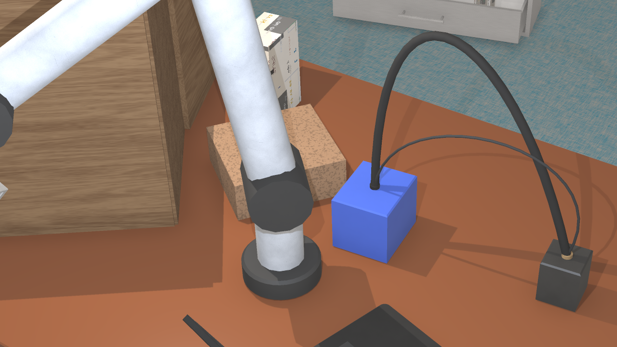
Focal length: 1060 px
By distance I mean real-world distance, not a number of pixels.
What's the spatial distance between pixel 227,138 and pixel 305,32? 1.81 meters
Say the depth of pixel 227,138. 1.6 meters
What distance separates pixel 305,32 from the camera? 3.37 meters
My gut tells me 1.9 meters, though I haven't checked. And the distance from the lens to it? 3.37 meters
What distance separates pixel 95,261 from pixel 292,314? 0.3 meters
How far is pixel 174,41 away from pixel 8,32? 0.34 meters
